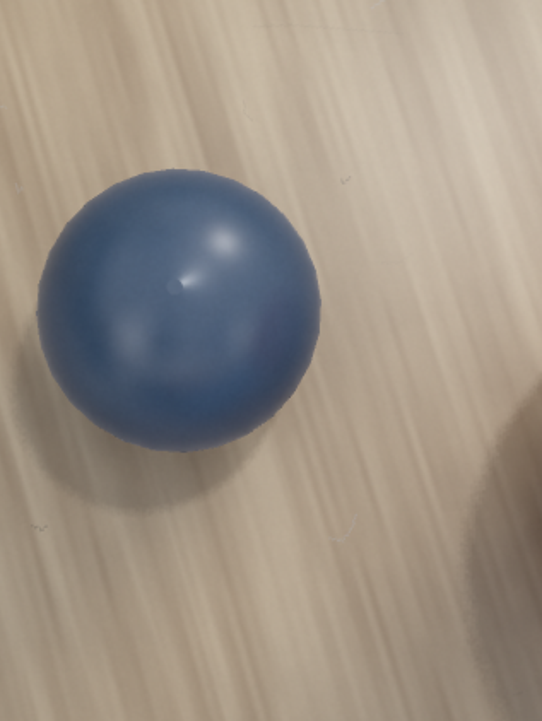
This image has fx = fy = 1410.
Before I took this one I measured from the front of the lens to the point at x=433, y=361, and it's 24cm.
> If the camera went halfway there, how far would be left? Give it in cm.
12 cm.
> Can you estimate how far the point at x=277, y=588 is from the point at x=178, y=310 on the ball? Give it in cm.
About 6.1 cm.
